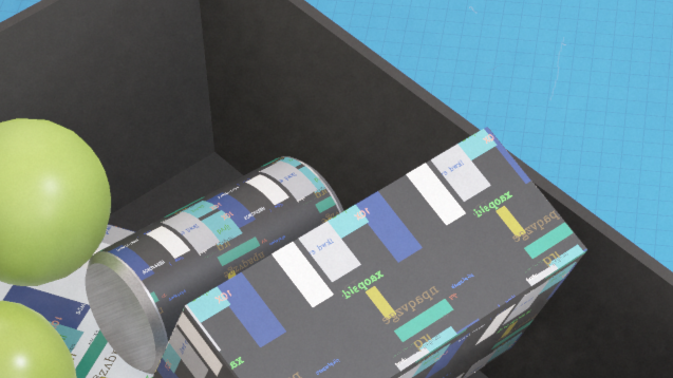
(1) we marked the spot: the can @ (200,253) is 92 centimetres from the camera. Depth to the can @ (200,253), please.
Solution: That's 92 centimetres.
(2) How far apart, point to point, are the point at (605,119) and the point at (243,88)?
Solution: It comes to 20 centimetres.
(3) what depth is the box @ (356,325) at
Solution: 81 centimetres.
